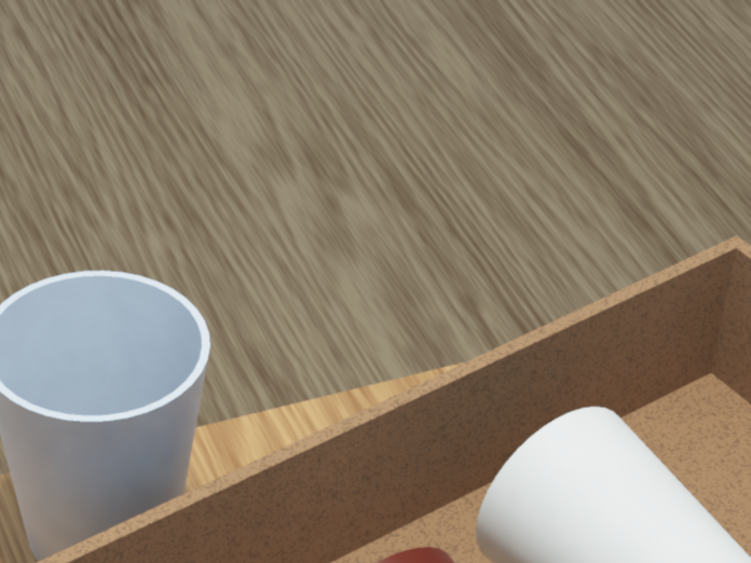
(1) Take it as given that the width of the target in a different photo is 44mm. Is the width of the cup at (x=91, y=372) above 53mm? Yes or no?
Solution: yes
